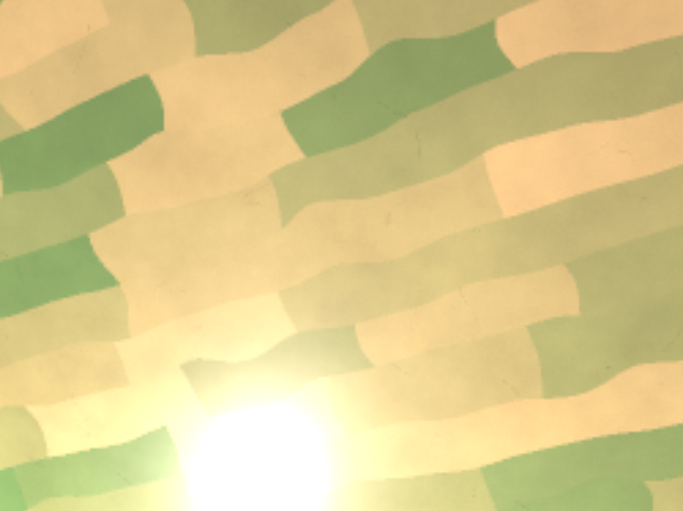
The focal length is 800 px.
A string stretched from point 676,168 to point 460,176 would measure 9 cm.
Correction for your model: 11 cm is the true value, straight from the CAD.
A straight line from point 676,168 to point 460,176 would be 11 cm long.
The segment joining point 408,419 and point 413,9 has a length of 25 cm.
